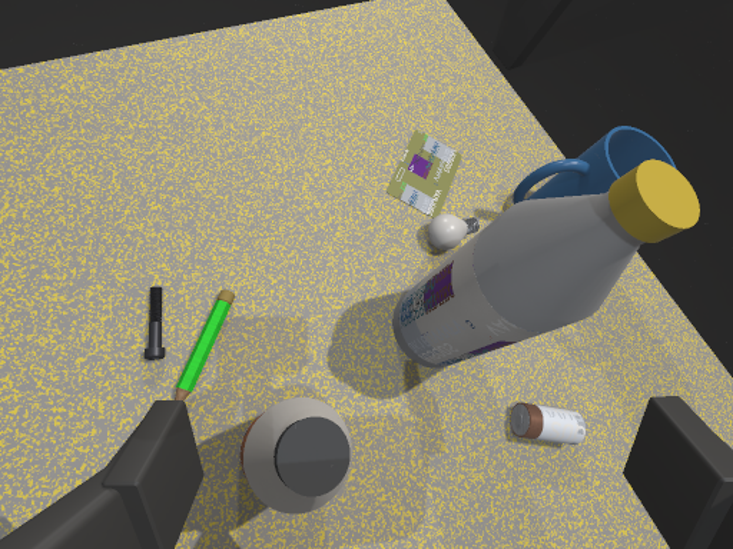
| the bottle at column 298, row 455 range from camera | 17 centimeters |
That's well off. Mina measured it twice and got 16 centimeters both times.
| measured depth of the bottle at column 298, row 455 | 16 centimeters |
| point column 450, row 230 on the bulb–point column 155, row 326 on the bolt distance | 21.8 centimeters |
